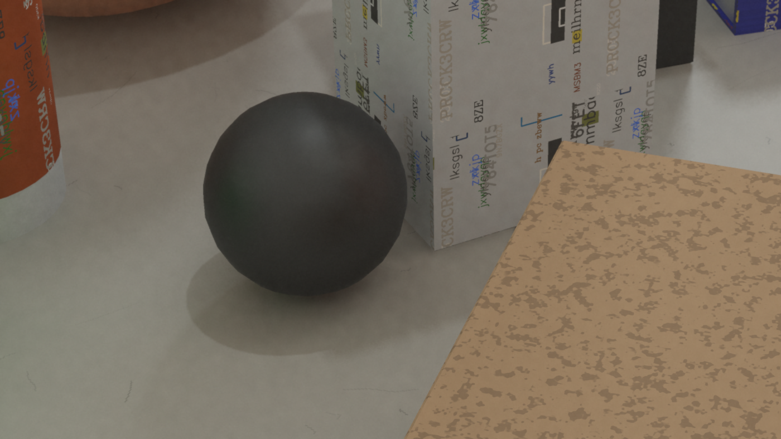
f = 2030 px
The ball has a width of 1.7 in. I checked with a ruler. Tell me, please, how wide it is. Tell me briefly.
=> 1.7 in wide.
